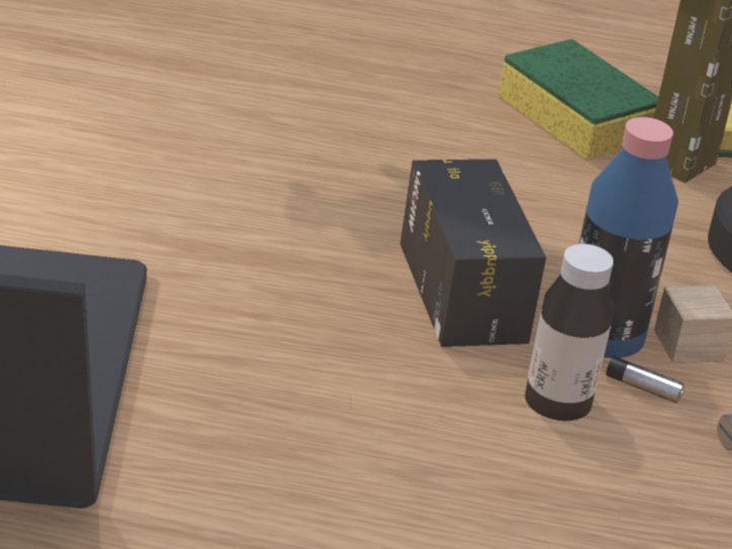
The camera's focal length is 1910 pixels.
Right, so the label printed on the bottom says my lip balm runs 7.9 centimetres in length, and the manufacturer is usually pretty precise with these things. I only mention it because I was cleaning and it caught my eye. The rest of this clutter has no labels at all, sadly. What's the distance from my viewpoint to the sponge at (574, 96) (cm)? 148.8 centimetres
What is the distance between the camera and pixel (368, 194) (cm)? 140.7 centimetres
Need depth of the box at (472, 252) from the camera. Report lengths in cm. 122.6 centimetres
